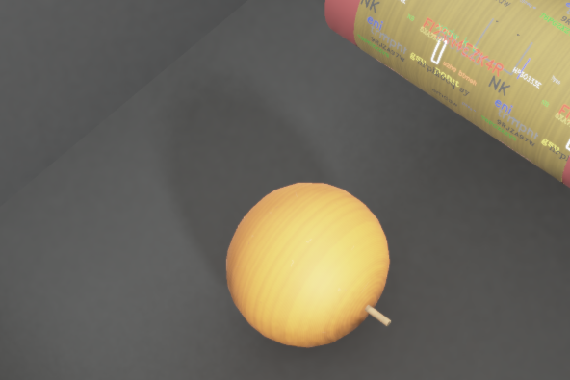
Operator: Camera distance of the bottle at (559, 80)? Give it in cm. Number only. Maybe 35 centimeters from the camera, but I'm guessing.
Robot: 36.8
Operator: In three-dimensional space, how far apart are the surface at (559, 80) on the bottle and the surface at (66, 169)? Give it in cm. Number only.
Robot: 21.6
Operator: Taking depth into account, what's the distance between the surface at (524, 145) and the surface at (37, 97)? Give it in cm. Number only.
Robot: 19.6
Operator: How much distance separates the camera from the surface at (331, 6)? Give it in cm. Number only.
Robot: 41.6
